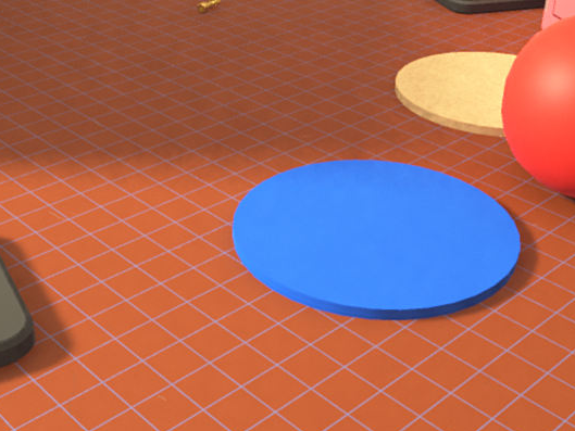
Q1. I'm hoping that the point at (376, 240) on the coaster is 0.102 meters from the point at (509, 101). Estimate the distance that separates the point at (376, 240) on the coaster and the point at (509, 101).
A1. Roughly 0.073 meters

